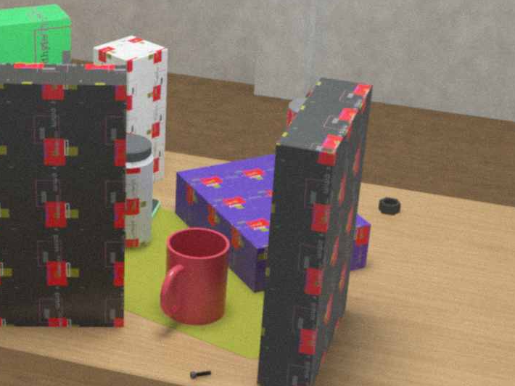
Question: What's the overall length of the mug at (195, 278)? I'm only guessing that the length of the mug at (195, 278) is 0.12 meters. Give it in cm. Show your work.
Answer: Depth ≈ 134.9 cm
Edges: (191, 324), (197, 228)
Apparent span = √((197 - 191)² + (324 - 228)²) = 96 px
Focal length ≈ 1180 px
True span = depth · apparent span / focal length = 134.9 · 96 / 1180 = 11.0 cm
